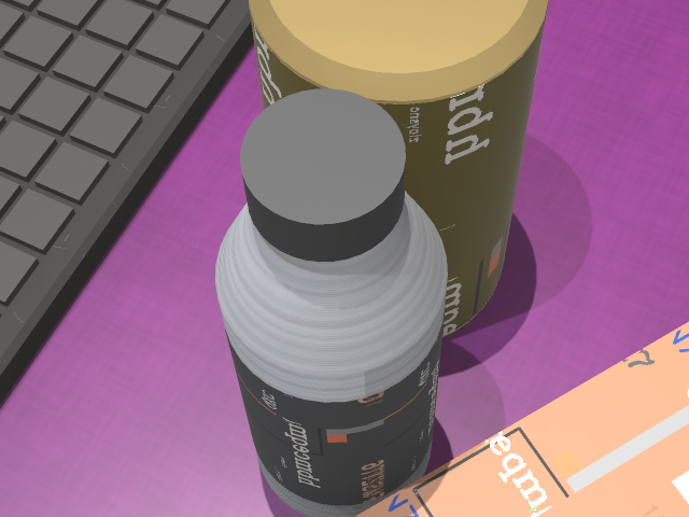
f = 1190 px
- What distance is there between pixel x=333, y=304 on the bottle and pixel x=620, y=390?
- 12 centimeters
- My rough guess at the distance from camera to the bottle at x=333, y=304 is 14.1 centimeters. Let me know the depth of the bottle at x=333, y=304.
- 22.9 centimeters
